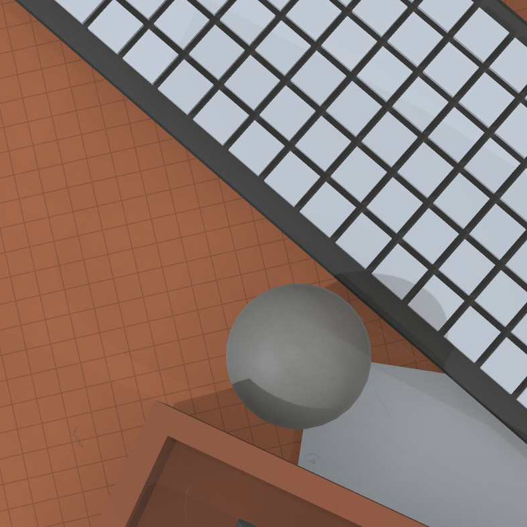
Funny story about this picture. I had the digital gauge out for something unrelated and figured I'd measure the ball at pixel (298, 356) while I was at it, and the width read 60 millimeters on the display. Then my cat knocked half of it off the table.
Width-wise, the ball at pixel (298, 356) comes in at 60 millimeters.
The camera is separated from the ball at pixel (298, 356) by 664 millimeters.
